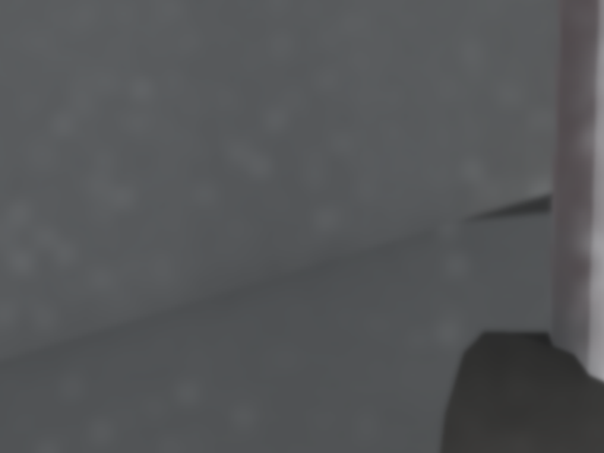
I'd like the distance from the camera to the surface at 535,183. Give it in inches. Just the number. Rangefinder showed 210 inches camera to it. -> 210
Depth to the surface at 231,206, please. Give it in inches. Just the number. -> 178.9
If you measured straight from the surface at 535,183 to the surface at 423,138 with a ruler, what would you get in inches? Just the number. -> 17.3
